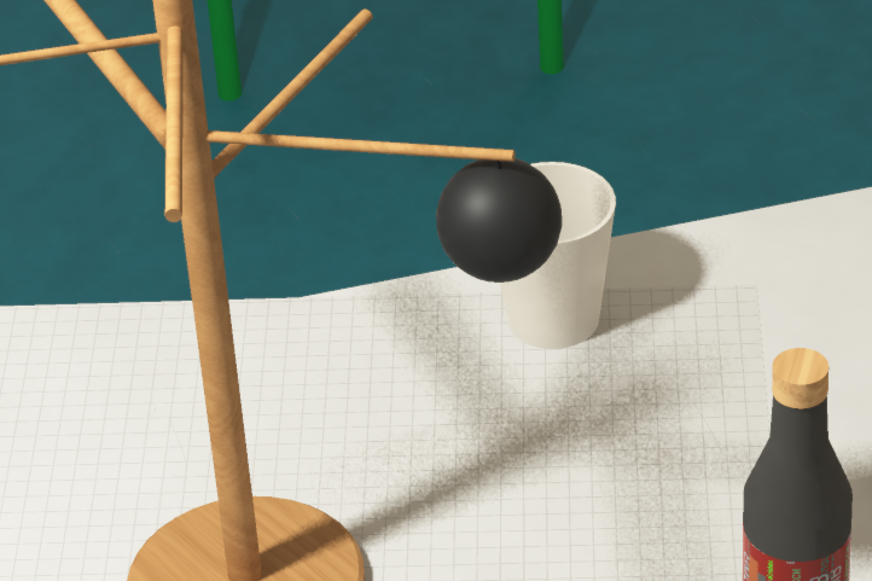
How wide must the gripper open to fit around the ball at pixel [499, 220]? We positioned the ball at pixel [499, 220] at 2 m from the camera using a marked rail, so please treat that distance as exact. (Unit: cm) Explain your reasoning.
Depth ≈ 200.0 cm (given)
Edge pixels: (436, 222), (560, 218)
Apparent size = √((560 - 436)² + (222 - 218)²) = 124 px
Focal length ≈ 3290 px
Physical size = depth · apparent size / focal length = 200.0 · 124 / 3290 = 7.5 cm
